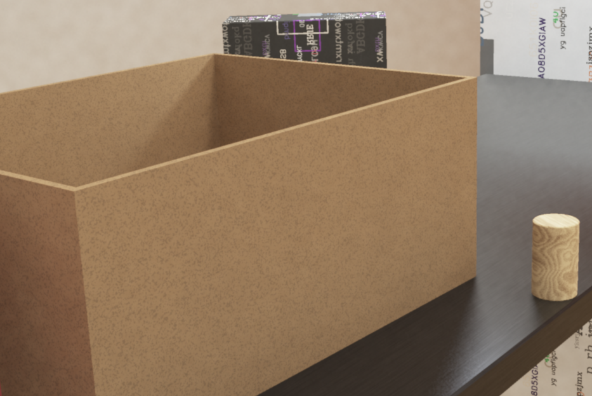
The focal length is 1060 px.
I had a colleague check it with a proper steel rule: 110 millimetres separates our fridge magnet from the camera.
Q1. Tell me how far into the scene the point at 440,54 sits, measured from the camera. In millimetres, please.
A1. 5220

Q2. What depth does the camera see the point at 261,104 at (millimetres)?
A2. 1005

